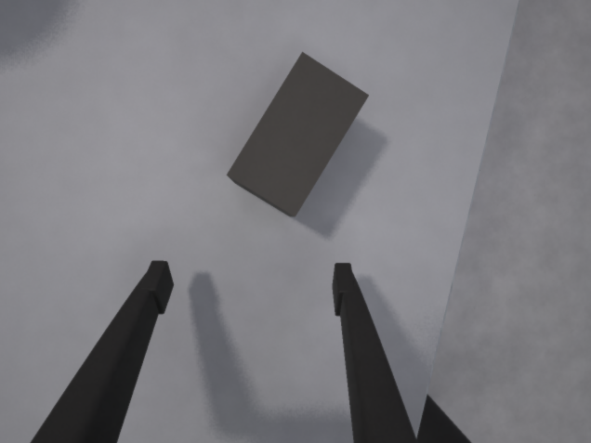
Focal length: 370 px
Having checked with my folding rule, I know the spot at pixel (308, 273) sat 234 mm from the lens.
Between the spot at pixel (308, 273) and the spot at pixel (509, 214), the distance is 1203 mm.
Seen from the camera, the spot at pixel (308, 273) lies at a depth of 234 mm.
